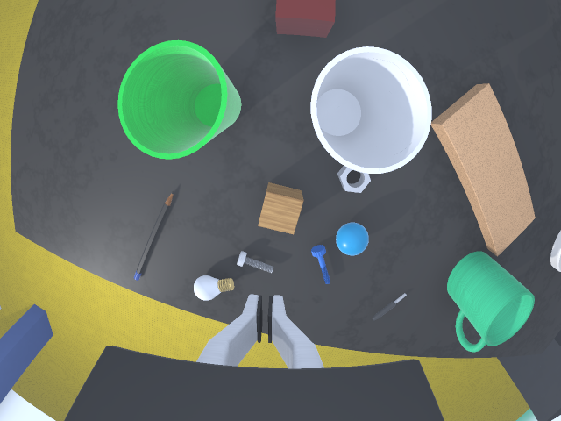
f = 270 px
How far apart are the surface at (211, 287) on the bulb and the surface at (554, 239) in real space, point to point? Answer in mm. 517
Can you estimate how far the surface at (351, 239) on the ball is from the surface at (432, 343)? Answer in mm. 260
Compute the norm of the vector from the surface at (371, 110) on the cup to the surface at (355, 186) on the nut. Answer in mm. 72
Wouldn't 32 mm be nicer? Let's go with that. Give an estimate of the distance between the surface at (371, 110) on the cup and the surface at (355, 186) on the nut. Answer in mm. 72
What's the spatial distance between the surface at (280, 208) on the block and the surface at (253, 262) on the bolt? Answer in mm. 76
